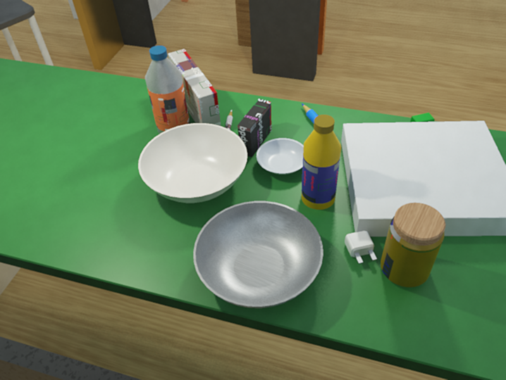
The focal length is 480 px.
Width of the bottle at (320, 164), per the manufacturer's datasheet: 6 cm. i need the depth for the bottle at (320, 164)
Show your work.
Real size: about 6.0 cm (from the question)
Edges: (303, 161), (339, 162)
Size in pixels = sqrt((339 - 303)^2 + (162 - 161)^2) = 36 px
Depth = focal length * real size / size in pixels = 480 * 6.0 / 36 = 80.0 cm
